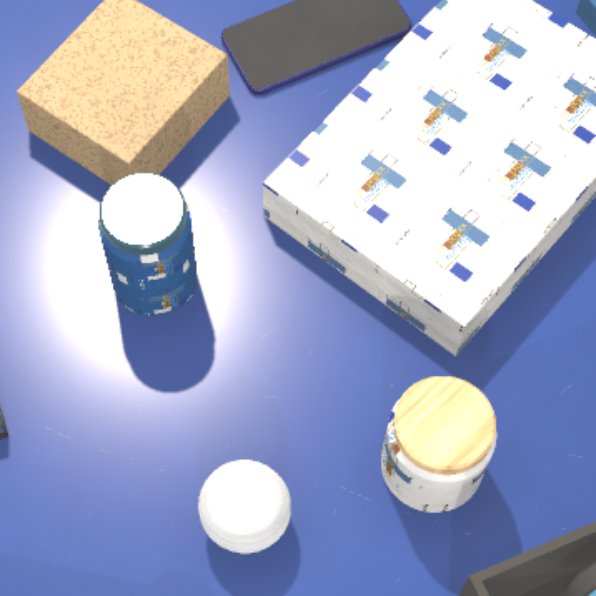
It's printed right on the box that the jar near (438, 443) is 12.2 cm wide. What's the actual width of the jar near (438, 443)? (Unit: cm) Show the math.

Actual size = 12.2 cm (your figure)
So the width is 12.2 cm.
